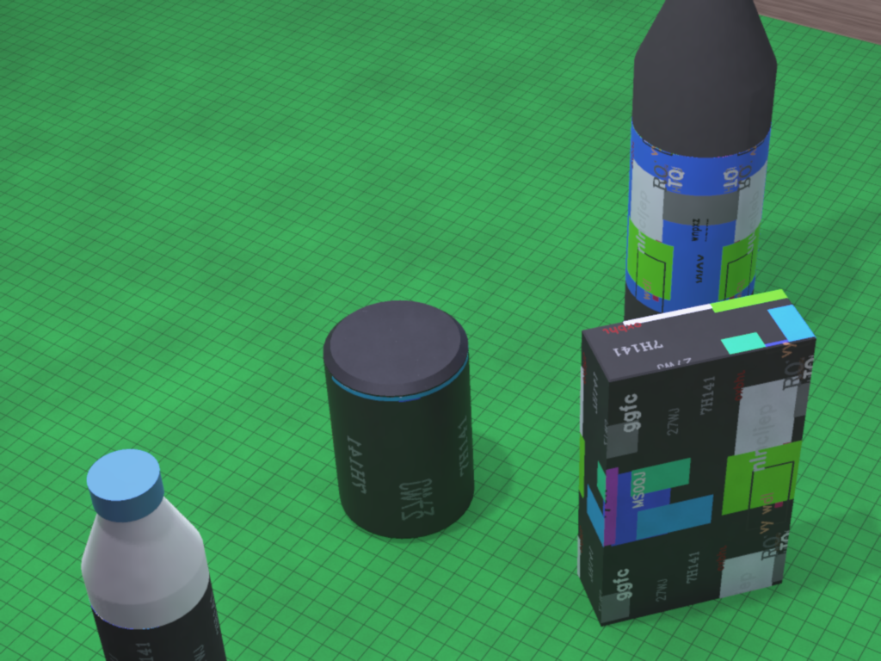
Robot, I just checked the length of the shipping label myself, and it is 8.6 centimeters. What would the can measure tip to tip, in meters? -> 0.126 metres.
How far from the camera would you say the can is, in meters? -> 0.79 metres.
